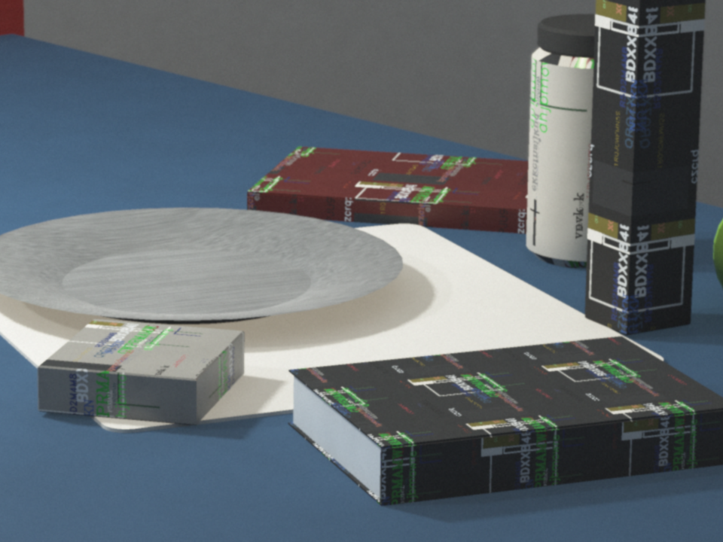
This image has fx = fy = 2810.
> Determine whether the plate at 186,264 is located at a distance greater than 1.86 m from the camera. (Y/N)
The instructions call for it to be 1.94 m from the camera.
N
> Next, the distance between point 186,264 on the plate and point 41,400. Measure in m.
0.27
